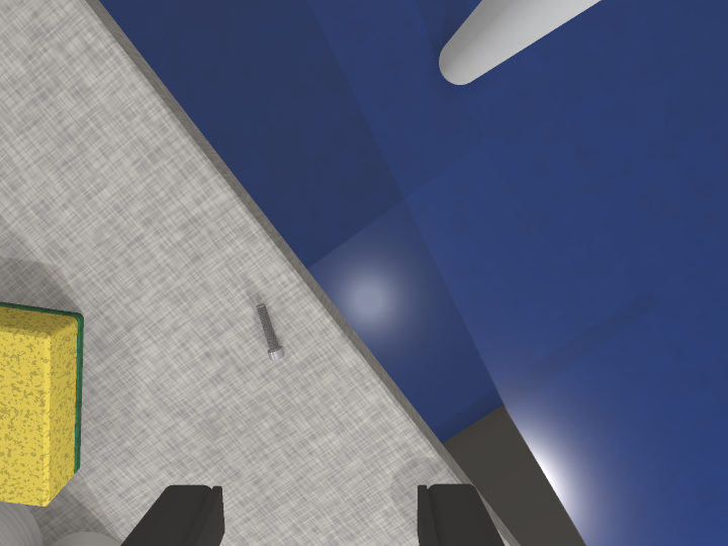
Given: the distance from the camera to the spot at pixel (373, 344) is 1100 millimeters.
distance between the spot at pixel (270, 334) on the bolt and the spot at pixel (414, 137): 796 millimeters.
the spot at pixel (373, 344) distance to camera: 1100 millimeters.
